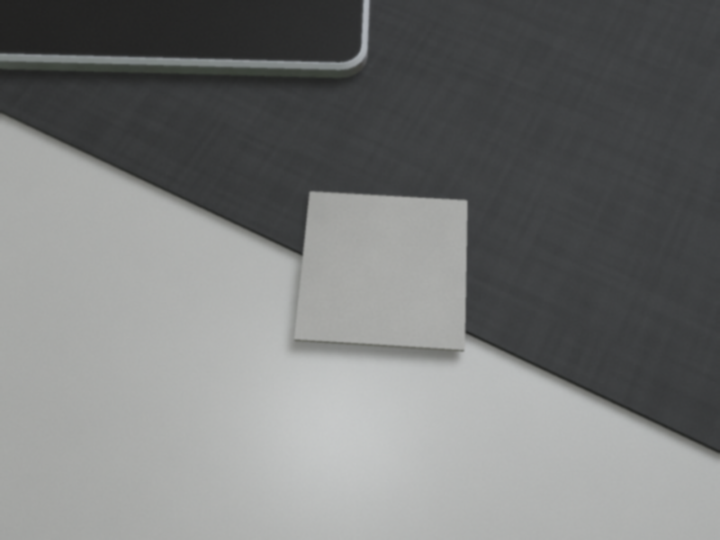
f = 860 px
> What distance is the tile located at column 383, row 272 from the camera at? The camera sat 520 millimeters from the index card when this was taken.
295 millimeters
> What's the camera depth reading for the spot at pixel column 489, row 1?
348 millimeters
